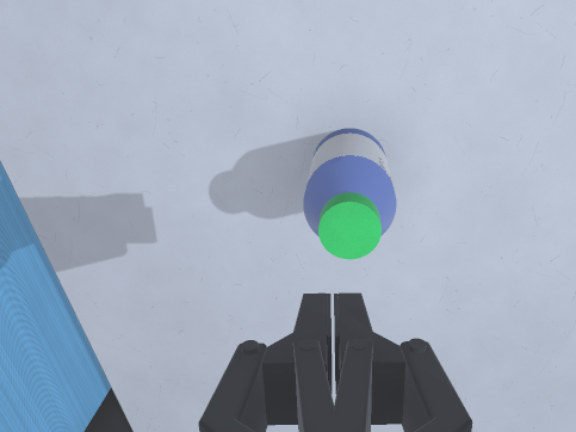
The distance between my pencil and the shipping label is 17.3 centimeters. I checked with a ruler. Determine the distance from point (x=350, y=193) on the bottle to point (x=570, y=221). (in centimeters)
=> 19 centimeters.
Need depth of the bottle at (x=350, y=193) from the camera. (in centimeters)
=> 24.8 centimeters.
